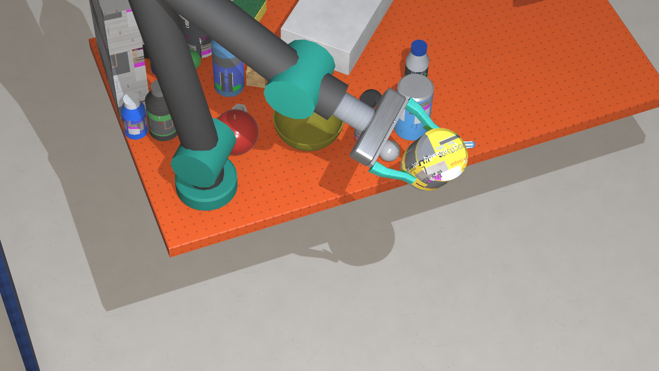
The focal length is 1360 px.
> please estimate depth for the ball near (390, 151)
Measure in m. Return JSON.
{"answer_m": 2.48}
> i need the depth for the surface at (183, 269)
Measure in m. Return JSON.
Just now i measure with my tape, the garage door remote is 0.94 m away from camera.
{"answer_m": 3.3}
